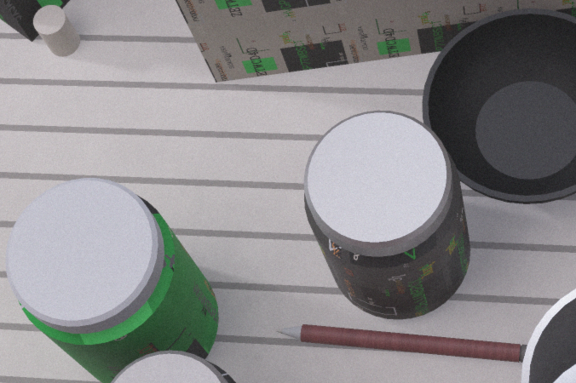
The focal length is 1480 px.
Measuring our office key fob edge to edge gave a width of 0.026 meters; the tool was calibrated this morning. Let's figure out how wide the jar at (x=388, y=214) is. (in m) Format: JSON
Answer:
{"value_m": 0.066}
